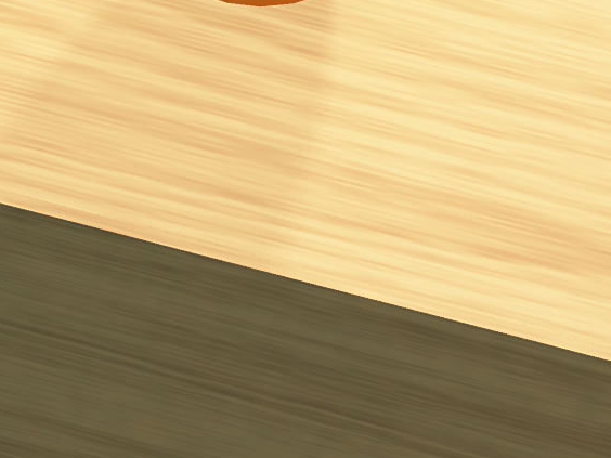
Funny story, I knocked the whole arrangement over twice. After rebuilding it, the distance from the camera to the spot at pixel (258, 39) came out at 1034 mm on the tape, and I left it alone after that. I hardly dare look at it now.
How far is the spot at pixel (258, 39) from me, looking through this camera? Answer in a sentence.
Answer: The camera sees the spot at pixel (258, 39) at a depth of 1034 mm.
